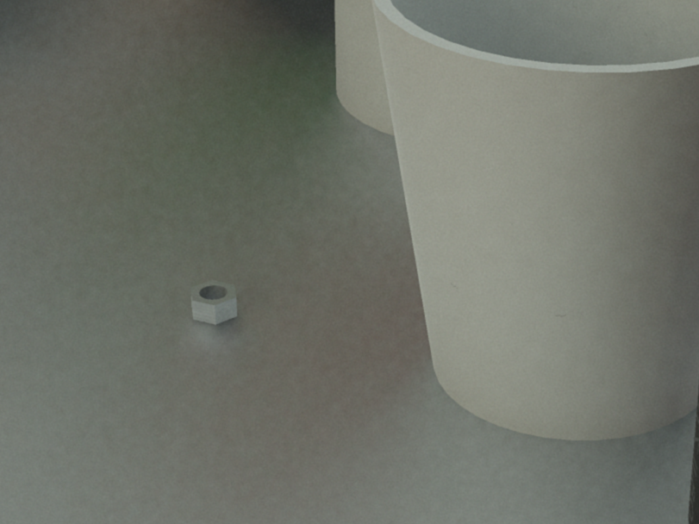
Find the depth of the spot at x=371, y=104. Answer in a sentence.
The camera is separated from the spot at x=371, y=104 by 0.531 metres.

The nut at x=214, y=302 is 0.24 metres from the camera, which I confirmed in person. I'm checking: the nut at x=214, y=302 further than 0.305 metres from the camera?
No

